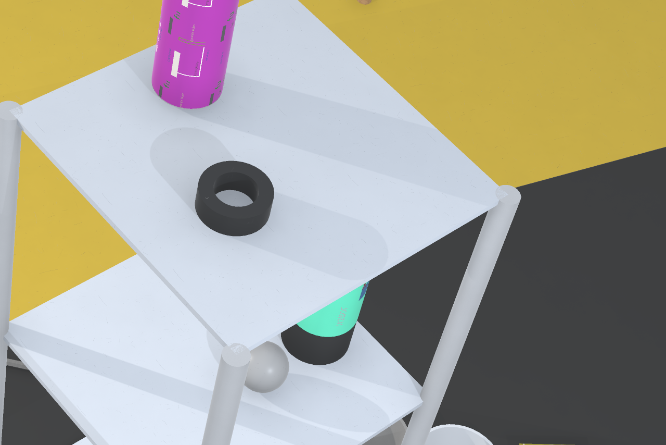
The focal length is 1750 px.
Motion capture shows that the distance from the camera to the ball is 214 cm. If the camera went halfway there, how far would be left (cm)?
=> That would be 107 cm.
